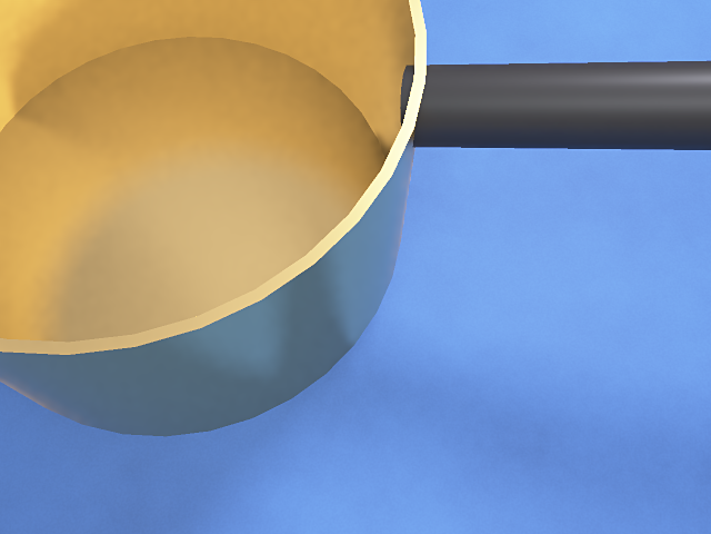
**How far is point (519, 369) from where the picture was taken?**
~27.2cm.

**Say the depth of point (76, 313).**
~27.8cm.

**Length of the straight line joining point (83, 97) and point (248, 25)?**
~7.1cm.

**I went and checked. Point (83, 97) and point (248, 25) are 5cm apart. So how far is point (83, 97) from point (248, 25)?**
5cm.

